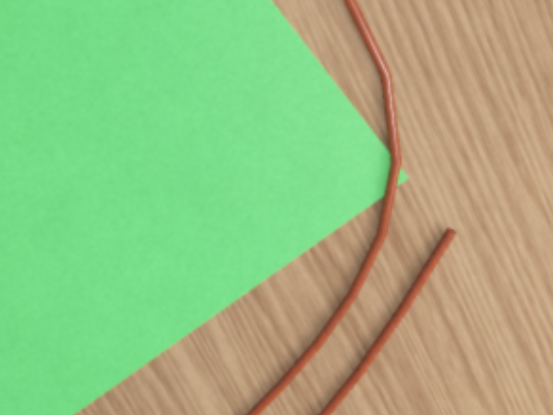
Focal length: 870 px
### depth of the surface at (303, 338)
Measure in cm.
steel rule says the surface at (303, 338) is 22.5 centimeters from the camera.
22.5

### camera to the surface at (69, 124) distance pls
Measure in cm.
19.8

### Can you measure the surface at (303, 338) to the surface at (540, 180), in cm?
6.8

